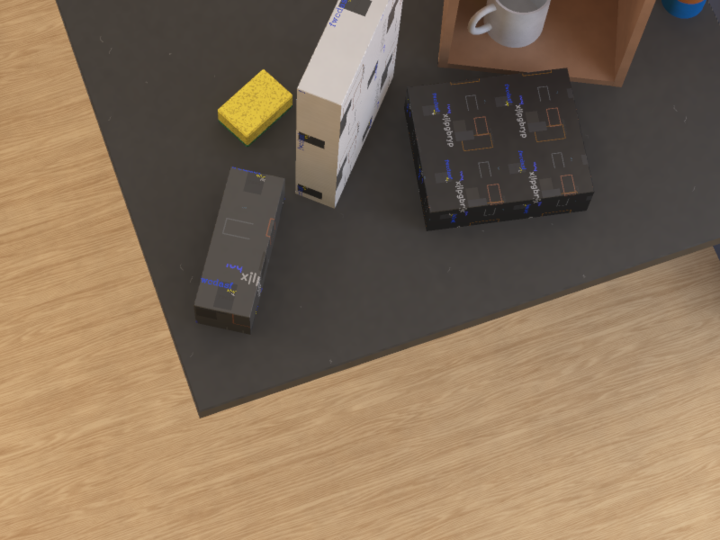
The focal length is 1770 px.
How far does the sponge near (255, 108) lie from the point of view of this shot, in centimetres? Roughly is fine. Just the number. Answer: 231
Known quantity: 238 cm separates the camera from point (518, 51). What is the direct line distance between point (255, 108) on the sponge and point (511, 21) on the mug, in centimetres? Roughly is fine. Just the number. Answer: 36
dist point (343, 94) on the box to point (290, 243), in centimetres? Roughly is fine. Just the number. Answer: 32
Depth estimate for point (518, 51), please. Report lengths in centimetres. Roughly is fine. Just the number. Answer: 238
